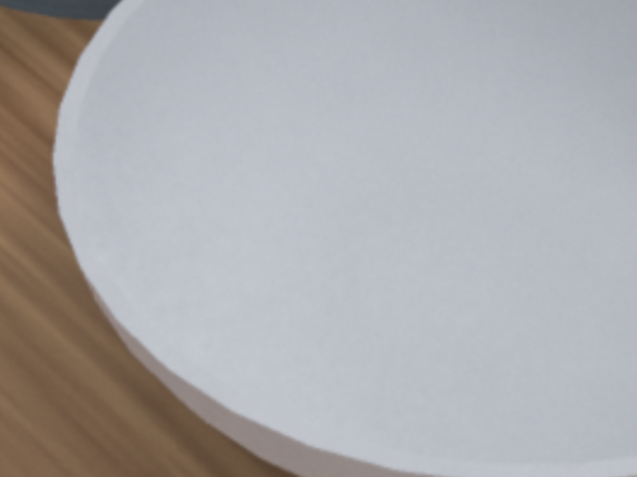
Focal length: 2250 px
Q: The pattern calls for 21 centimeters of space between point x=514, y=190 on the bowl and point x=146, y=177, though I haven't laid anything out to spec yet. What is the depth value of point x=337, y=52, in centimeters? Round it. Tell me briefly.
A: Around 38 centimeters.
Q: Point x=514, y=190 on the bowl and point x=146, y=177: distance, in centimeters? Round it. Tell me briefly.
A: Around 6 centimeters.
